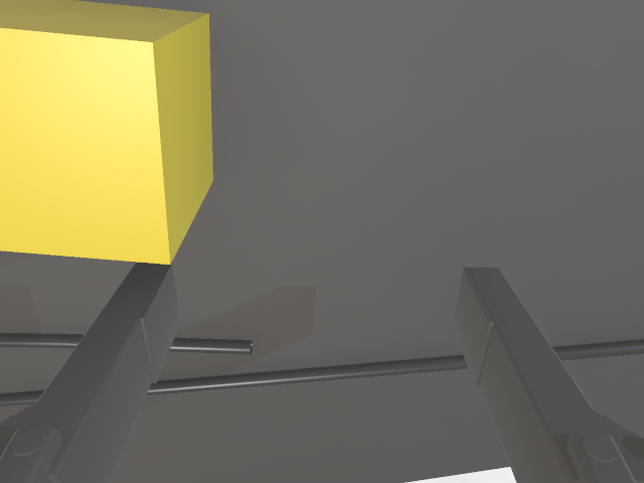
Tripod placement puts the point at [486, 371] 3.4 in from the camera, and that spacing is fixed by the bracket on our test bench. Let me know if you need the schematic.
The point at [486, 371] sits 3.4 in from the camera.
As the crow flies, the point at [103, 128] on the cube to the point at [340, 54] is 2 in.
